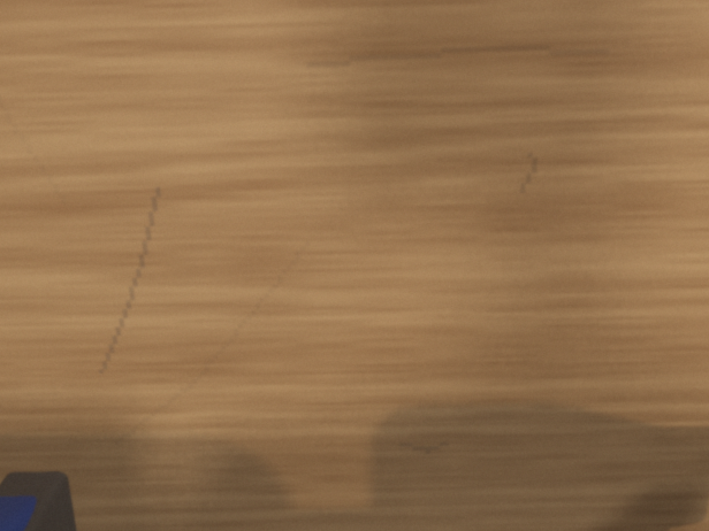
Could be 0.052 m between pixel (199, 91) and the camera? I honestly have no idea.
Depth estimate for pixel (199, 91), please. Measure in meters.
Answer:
Roughly 0.097 m.
